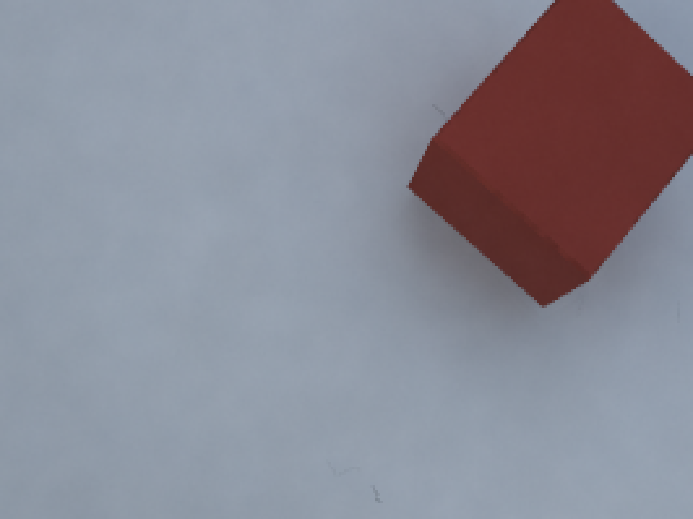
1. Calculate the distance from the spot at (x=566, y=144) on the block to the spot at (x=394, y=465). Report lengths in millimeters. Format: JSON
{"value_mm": 78}
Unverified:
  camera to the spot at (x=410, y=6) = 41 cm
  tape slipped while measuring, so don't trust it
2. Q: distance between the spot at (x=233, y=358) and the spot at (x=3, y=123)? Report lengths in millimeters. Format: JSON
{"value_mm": 68}
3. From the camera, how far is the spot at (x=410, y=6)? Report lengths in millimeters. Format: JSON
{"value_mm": 235}
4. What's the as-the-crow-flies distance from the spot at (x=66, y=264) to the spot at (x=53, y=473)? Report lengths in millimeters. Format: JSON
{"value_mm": 44}
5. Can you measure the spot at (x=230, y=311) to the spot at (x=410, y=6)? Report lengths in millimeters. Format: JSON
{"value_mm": 82}
